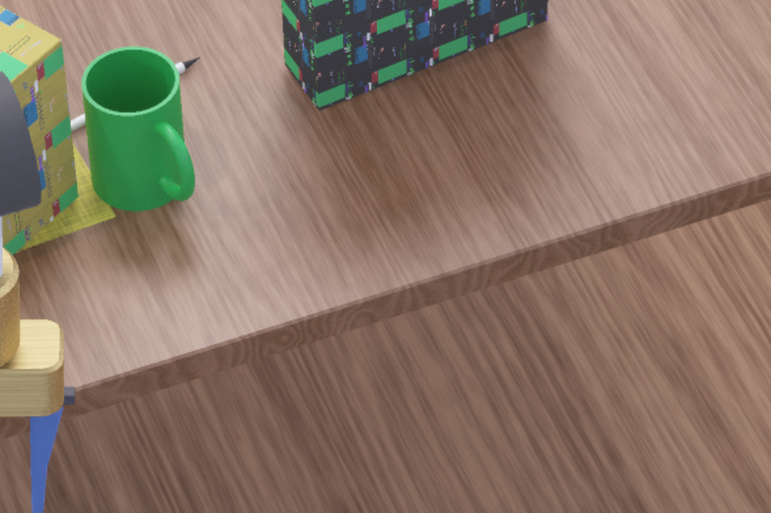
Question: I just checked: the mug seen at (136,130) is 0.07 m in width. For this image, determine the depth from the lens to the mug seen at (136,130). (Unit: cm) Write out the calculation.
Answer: Physical size ~ 7.0 cm (given)
Edges: (87, 136), (182, 121)
Size in pixels = sqrt((182 - 87)**2 + (136 - 121)**2) = 96 px
Focal length ~ 3850 px
Distance from the camera = focal length * physical size / size in pixels = 3850 * 7.0 / 96 = 280.7 cm
